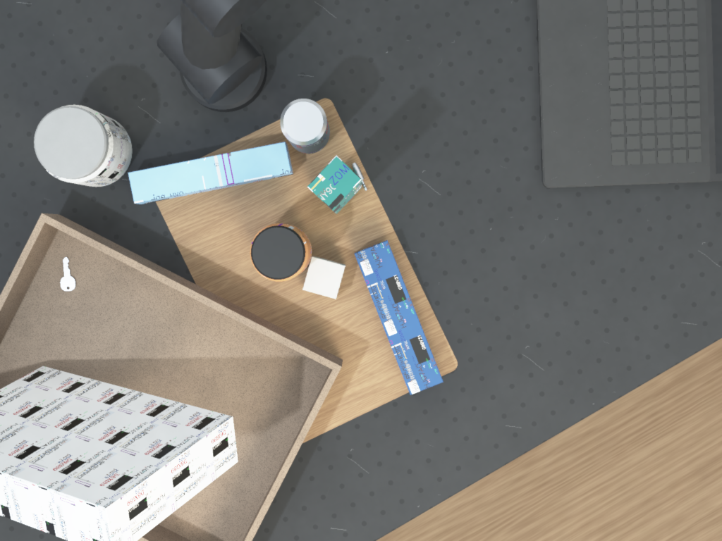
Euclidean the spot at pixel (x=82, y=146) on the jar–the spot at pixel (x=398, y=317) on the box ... 42 cm
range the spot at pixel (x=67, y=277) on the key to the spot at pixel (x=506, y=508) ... 100 cm
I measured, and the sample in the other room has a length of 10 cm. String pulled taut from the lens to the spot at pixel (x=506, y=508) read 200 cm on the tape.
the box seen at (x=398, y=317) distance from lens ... 133 cm
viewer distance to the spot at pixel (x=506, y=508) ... 200 cm
